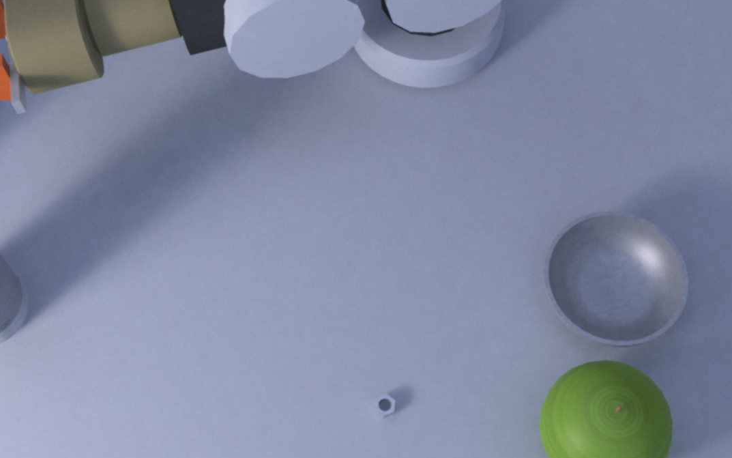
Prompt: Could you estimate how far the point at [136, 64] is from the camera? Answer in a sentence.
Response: In camera coordinates, the point at [136, 64] has a depth of 83 centimetres.

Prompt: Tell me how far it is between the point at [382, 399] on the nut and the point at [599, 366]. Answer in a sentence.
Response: The point at [382, 399] on the nut and the point at [599, 366] are 14.4 centimetres apart.

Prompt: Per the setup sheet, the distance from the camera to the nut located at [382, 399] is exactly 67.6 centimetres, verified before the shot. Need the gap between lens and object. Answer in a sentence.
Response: The range from the camera to the nut located at [382, 399] is 67.6 centimetres.

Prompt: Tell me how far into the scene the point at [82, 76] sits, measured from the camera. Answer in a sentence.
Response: The z-distance from the camera to the point at [82, 76] is 67.1 centimetres.

